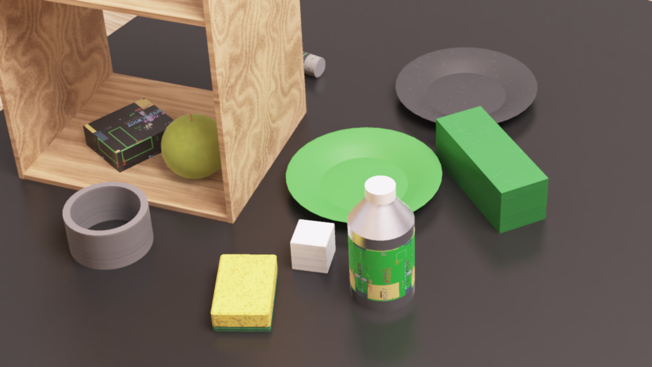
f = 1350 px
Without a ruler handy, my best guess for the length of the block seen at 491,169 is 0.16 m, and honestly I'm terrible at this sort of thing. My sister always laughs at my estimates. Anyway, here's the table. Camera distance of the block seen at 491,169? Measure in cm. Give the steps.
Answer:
True span ≈ 16.3 cm
Endpoints: (447, 115), (536, 221)
Span in pixels = sqrt((536 - 447)^2 + (221 - 115)^2) = 138 px
Distance = focal length * true span / span in pixels = 1350 * 16.3 / 138 = 159.5 cm
